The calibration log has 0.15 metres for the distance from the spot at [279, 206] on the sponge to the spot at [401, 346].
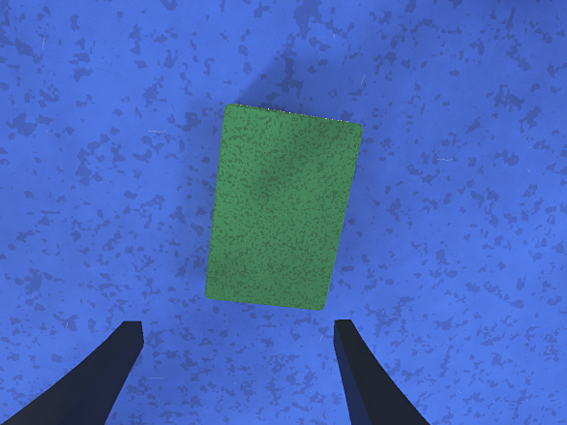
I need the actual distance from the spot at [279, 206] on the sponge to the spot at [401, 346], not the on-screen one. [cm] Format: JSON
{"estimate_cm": 15}
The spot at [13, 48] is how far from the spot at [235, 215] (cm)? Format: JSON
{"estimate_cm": 14.6}
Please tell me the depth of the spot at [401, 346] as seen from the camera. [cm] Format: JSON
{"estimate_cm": 25.2}
